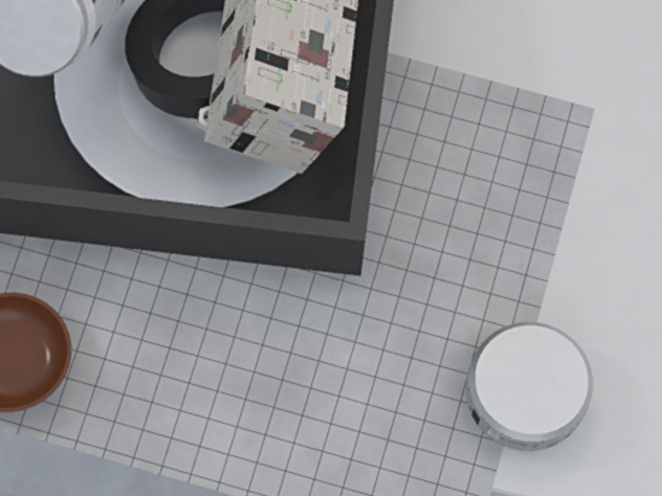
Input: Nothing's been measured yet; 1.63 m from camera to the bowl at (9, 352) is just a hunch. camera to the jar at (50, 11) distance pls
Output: 1.43 m
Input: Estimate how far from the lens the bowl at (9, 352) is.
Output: 1.52 m
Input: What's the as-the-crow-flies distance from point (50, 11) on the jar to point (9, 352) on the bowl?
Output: 0.25 m
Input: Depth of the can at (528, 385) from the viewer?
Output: 1.49 m
